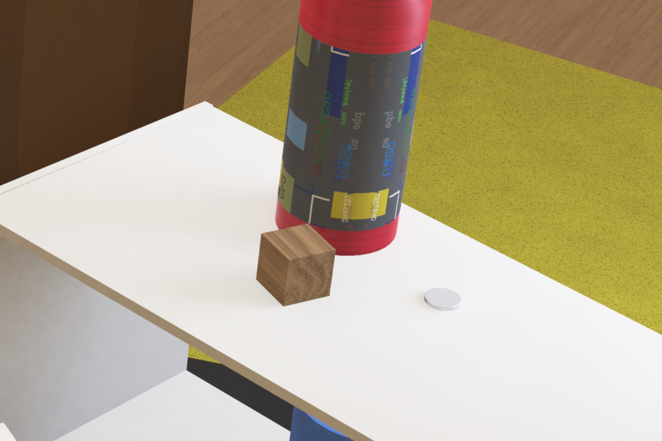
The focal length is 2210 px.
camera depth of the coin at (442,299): 1.12 m
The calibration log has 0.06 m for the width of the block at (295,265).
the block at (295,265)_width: 0.06 m
